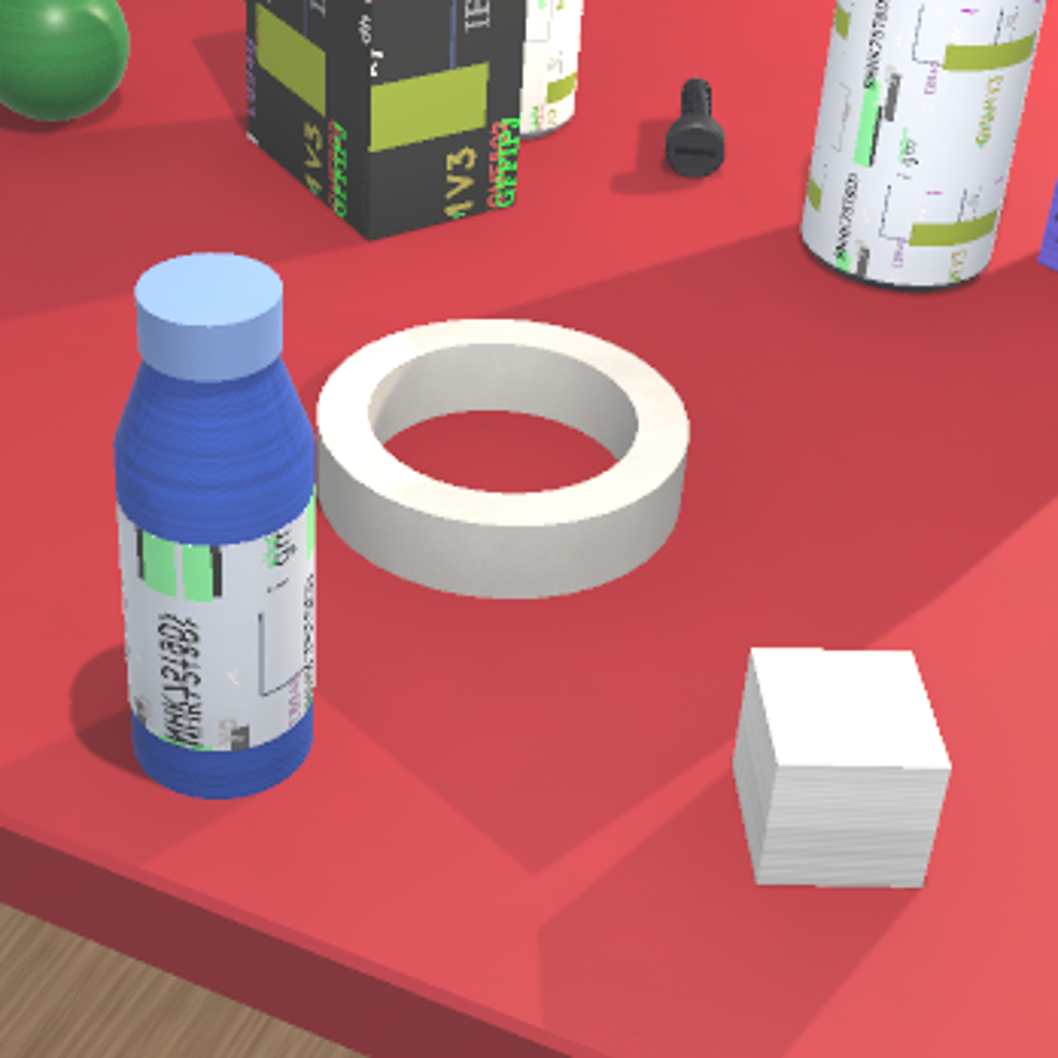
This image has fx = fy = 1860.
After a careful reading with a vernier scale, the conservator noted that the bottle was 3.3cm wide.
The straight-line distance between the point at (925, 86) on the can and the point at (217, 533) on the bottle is 25.7cm.
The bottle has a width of 3.3cm.
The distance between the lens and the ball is 56.4cm.
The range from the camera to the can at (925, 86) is 48.4cm.
